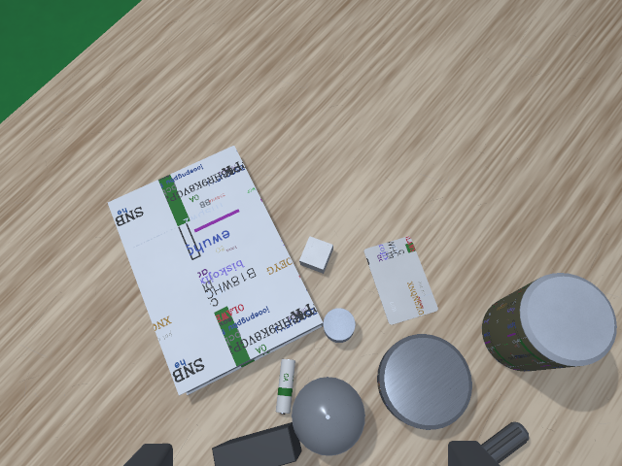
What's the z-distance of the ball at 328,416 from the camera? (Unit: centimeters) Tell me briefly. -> 38.5 centimetres, roughly.
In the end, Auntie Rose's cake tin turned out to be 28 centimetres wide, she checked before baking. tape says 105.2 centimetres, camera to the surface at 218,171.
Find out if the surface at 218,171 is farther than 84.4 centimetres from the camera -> yes
